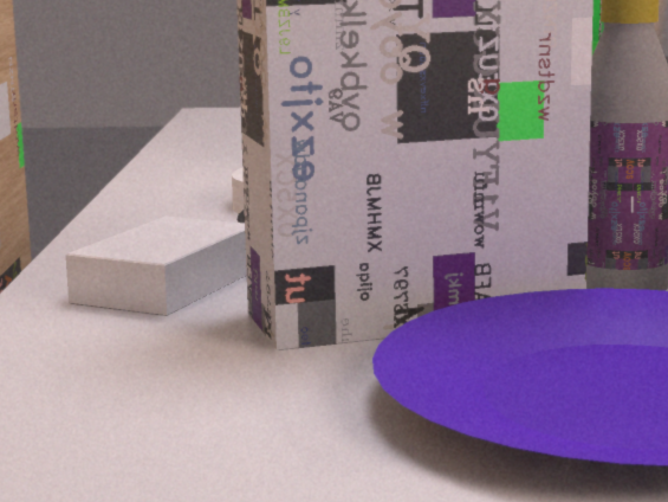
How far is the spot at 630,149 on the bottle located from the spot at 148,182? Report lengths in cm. 46.3 centimetres
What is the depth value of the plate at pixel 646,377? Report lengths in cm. 58.5 centimetres
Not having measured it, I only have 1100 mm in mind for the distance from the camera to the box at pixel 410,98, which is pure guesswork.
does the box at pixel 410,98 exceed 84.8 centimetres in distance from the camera No
